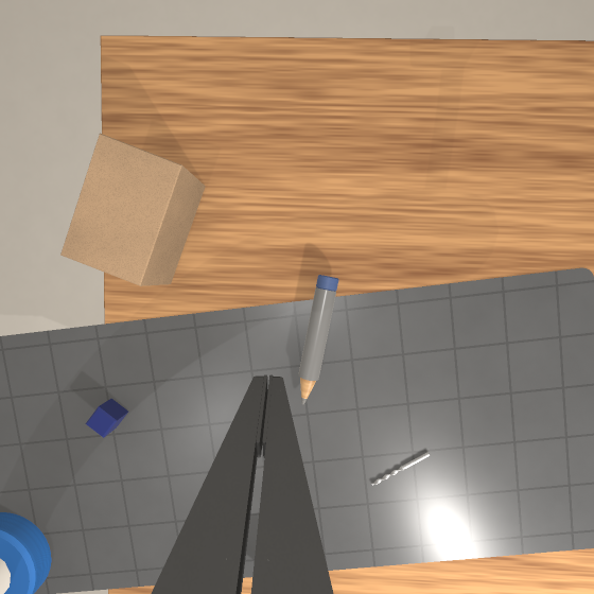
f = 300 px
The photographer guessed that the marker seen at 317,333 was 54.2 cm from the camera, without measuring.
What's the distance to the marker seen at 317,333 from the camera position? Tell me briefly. Roughly 25 cm.
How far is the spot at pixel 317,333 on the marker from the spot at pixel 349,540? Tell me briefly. approx 20.5 cm
